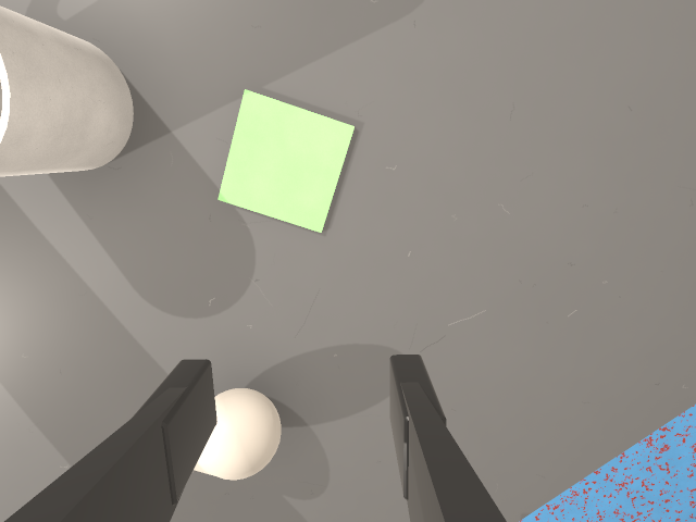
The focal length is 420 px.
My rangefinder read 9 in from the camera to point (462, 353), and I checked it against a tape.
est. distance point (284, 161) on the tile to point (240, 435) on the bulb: 5.2 in
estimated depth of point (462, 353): 9 in
